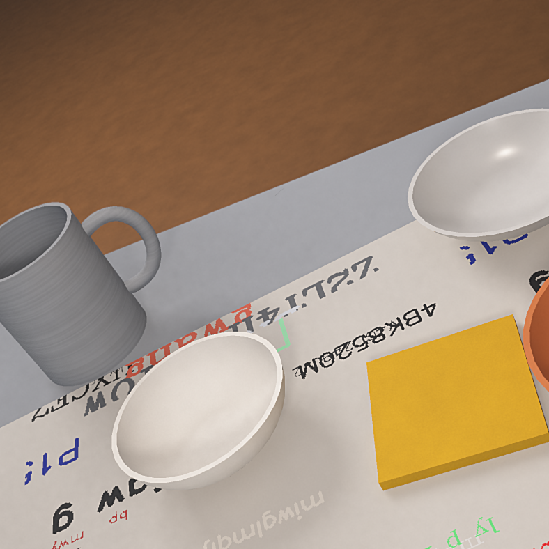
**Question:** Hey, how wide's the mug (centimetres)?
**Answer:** Probably around 11.2 centimeters.

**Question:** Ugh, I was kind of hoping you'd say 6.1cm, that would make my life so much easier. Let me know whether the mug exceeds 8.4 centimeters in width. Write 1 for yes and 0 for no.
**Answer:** 1

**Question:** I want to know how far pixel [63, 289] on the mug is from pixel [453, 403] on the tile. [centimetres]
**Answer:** approx 25.6 centimeters

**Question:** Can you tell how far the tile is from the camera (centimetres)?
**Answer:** It's roughly 43.9 centimeters from the lens.

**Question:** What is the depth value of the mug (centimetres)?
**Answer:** 55.7 centimeters, roughly.

